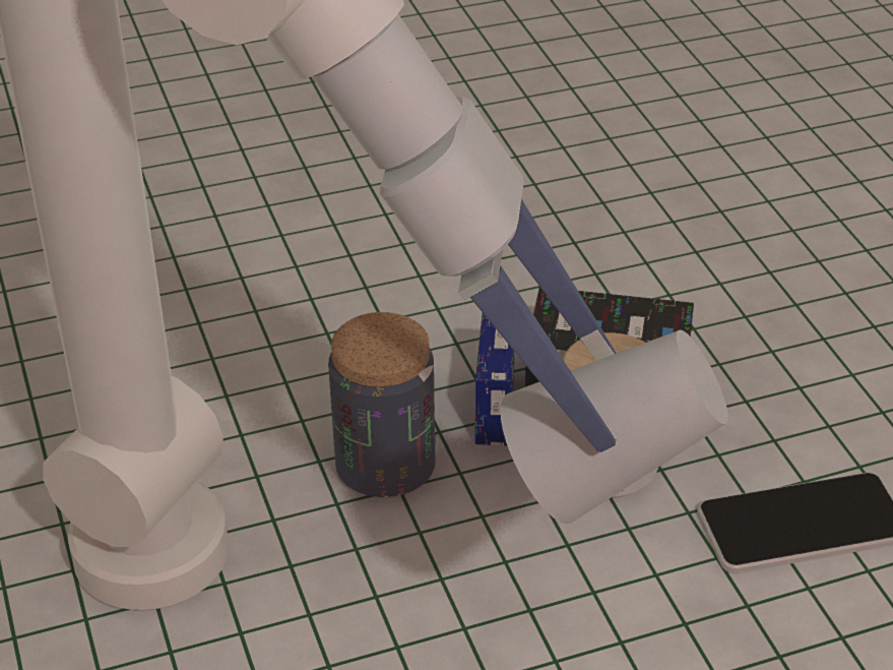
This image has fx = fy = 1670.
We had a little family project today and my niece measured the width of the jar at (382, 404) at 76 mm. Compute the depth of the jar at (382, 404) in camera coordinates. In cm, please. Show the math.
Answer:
Real size = 7.6 cm (from the question)
Edge pixels: (331, 406), (434, 402)
Size in pixels = √((434 − 331)² + (406 − 402)²) = 103 px
Distance = focal length × real size / size in pixels = 1670 × 7.6 / 103 = 123.2 cm
